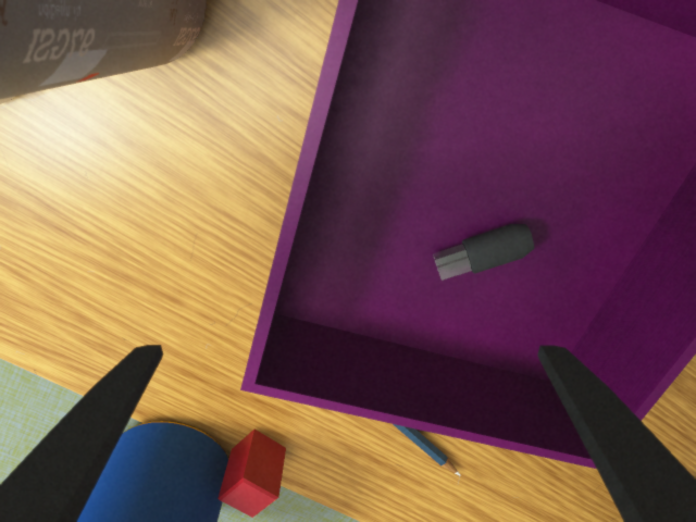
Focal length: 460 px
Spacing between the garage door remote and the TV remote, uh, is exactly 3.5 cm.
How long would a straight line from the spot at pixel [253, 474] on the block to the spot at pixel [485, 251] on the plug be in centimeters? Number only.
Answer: 17.6
